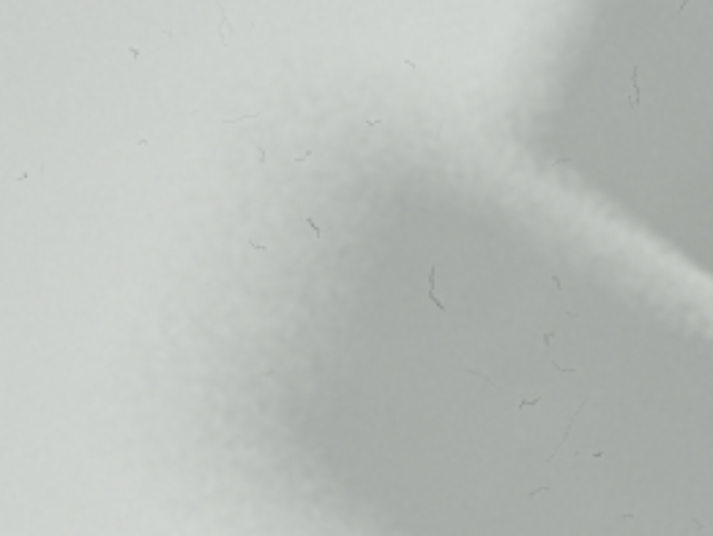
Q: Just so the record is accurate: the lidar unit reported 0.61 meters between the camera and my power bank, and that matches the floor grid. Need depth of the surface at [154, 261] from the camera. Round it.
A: 0.53 meters
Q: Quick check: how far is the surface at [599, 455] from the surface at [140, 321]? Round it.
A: 0.12 meters
